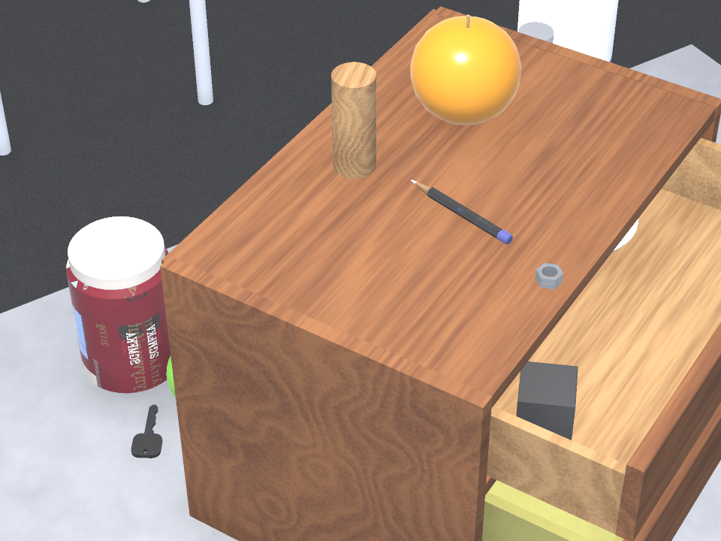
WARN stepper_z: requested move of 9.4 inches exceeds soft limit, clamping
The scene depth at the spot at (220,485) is 47.9 inches.
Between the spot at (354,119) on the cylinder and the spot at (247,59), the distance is 77.4 inches.
